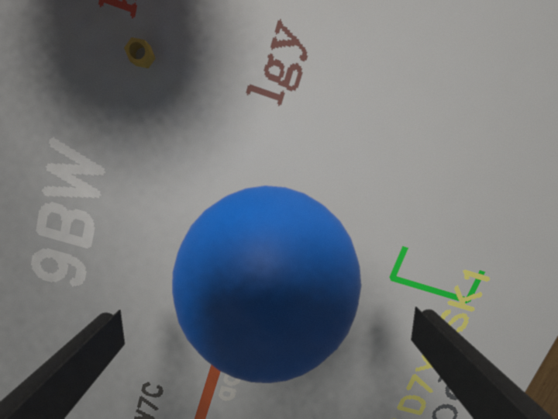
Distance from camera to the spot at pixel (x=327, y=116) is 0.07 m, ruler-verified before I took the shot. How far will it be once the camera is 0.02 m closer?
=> 0.05 m.
